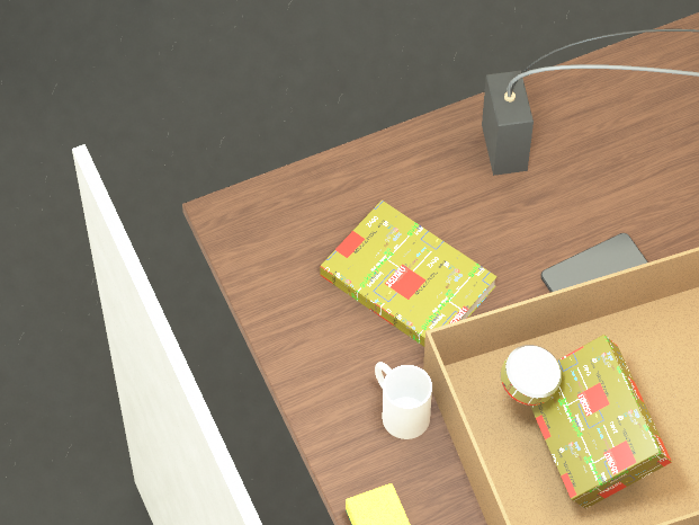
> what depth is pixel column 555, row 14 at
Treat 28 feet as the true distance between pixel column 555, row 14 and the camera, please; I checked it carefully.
28 feet.
